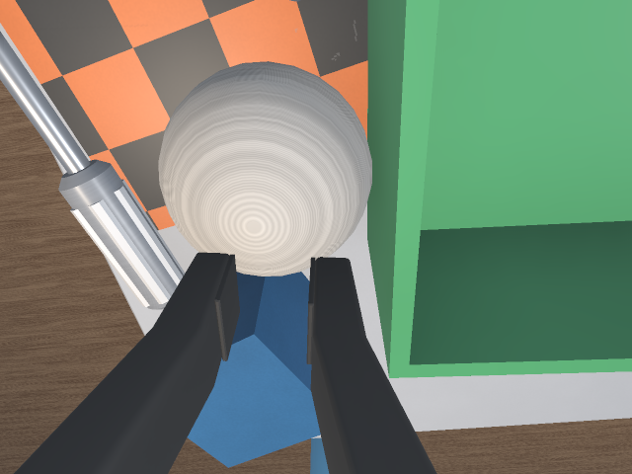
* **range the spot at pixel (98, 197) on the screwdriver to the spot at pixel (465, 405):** 195 mm.
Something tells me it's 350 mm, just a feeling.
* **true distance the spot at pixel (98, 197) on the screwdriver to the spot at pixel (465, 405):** 195 mm.
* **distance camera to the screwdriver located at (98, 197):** 133 mm.
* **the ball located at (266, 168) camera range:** 87 mm.
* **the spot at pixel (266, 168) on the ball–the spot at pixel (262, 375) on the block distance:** 70 mm.
